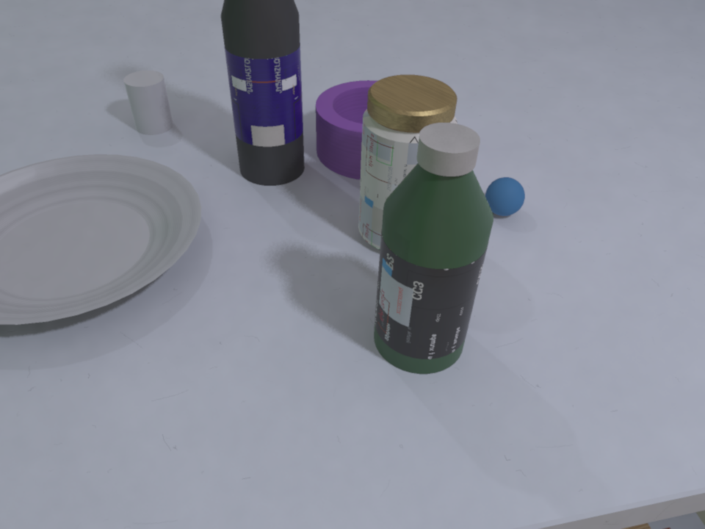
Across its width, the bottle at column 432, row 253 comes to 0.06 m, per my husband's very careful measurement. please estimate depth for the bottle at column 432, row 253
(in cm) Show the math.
Actual span ≈ 6.0 cm (your figure)
Edges: (381, 236), (484, 259)
Span in pixels = √((484 − 381)² + (259 − 236)²) = 106 px
Focal length ≈ 570 px
Distance = focal length × actual span / span in pixels = 570 × 6.0 / 106 = 32.3 cm
